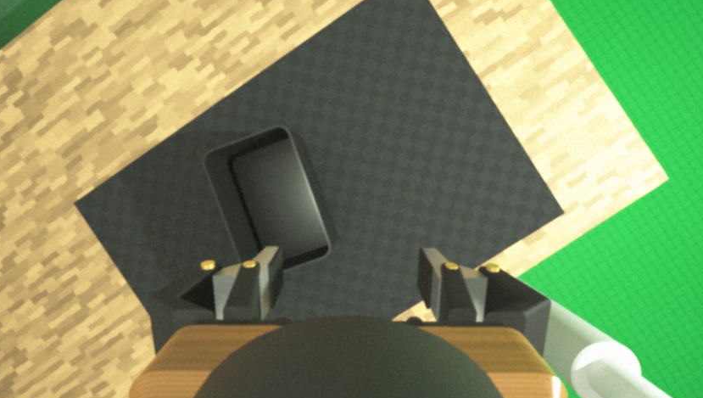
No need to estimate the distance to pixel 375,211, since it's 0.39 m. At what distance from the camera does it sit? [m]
0.39
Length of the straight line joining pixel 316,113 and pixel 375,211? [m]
0.134
